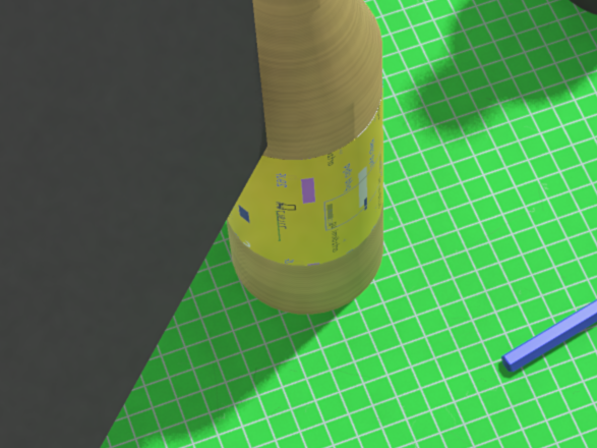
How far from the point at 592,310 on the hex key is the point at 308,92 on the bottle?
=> 17.6cm.
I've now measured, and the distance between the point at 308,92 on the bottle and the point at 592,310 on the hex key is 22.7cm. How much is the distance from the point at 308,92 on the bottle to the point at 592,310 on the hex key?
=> 22.7cm.
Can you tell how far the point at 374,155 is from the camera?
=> 89.2cm.
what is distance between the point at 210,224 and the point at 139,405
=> 18.2cm.
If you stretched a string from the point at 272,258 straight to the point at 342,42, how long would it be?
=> 15.8cm.
